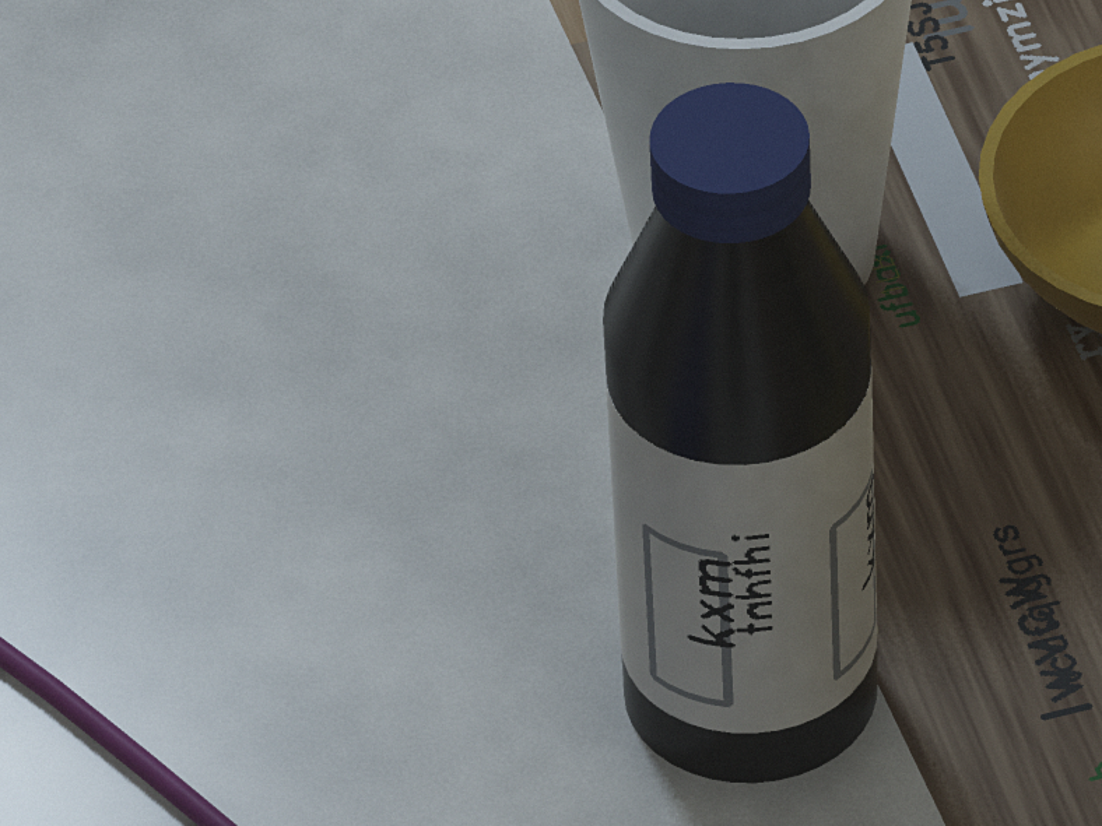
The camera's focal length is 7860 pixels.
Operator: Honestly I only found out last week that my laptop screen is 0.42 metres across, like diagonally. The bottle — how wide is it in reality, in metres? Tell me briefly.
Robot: The width across the bottle works out to 0.05 metres.
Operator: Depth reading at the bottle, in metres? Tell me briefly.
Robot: The bottle sits 1.49 metres from the camera.
